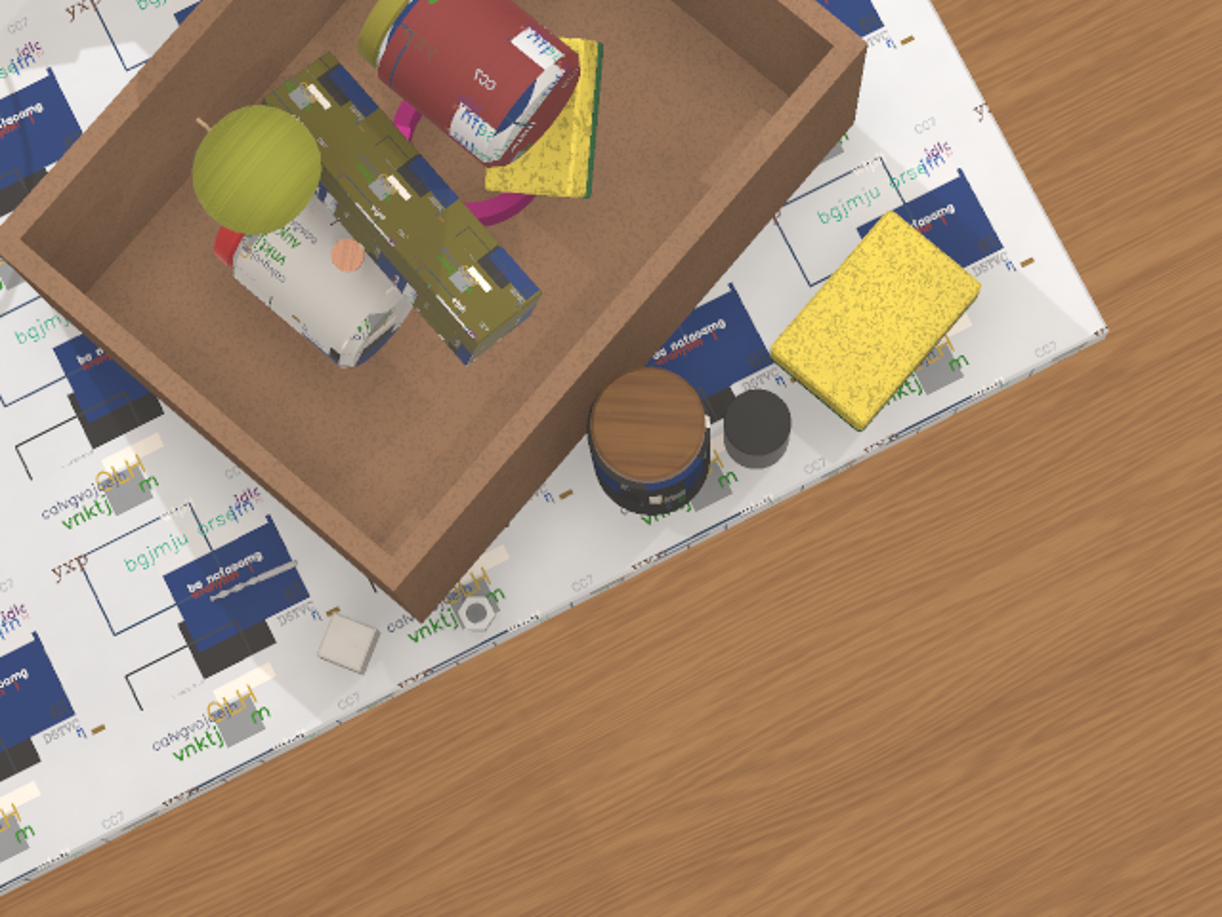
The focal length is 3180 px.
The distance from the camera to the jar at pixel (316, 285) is 1.85 m.
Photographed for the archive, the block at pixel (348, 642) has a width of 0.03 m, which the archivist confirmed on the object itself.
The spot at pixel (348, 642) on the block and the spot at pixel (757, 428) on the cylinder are 0.27 m apart.
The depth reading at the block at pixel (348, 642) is 1.84 m.
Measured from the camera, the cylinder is 1.83 m away.
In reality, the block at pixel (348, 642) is 0.03 m wide.
